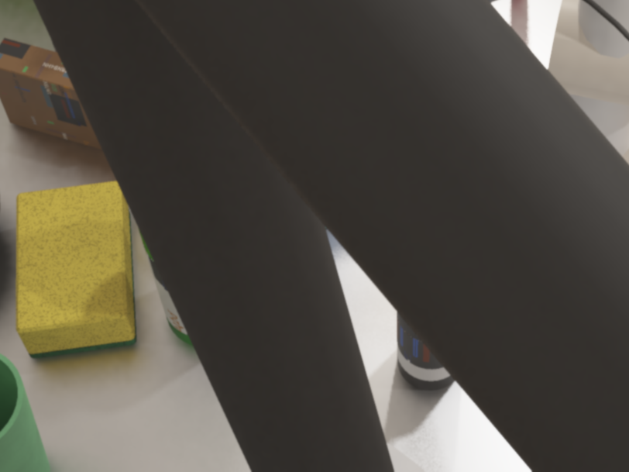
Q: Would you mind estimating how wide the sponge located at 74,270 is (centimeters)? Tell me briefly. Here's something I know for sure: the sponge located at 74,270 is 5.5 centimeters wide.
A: 5.5 centimeters wide.
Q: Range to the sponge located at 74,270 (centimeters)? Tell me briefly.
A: 65 centimeters from the camera.
